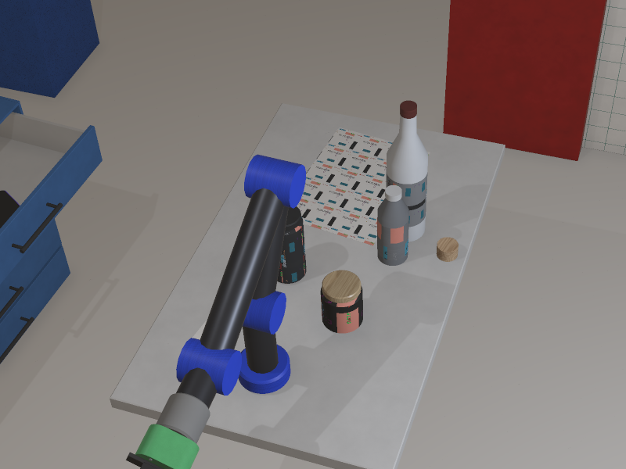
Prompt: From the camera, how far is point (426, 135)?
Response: Approximately 7.6 ft.

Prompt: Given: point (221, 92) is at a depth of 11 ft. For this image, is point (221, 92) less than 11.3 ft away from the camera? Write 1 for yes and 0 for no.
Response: 1

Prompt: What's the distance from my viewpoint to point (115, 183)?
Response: The depth is 10.1 ft.

